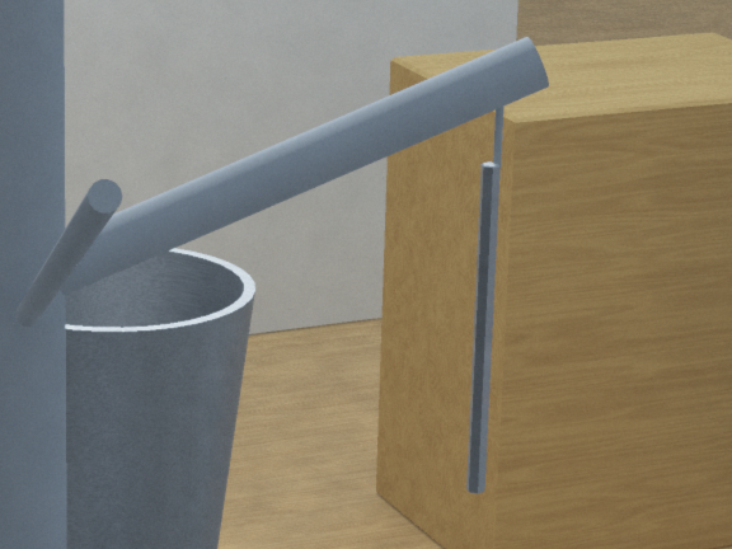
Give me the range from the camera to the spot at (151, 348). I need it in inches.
I'd say 26.6 inches.
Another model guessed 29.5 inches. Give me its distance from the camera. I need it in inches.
That's 26.6 inches.
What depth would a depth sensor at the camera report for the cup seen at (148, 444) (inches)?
Roughly 27 inches from the viewpoint.
